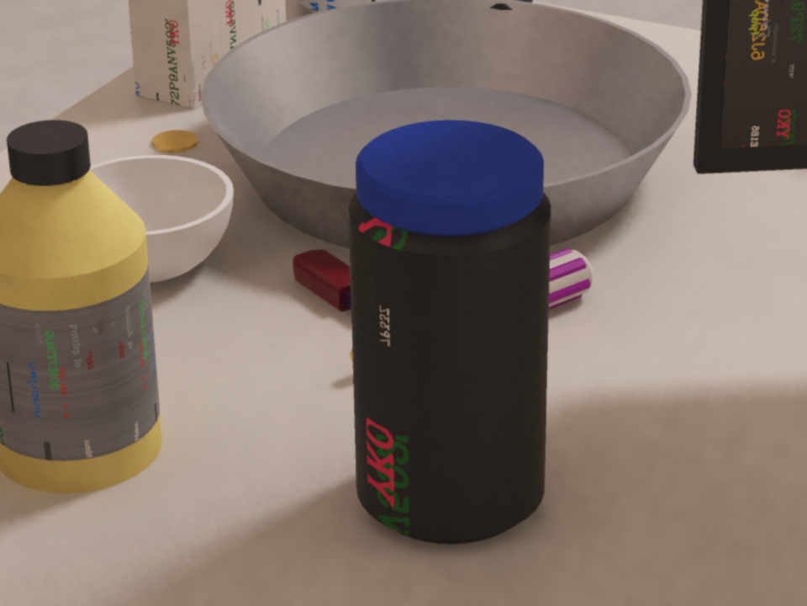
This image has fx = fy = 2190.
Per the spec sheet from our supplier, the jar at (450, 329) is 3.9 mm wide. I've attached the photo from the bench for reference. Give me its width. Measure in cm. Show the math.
3.9 mm can't be right, so I'll go by the picture.
Depth ≈ 79.1 cm
Endpoints: (352, 332), (547, 332)
Apparent size = 547 - 352 = 195 px
True size = depth * apparent size / focal length = 79.1 * 195 / 2190 = 7.0 cm
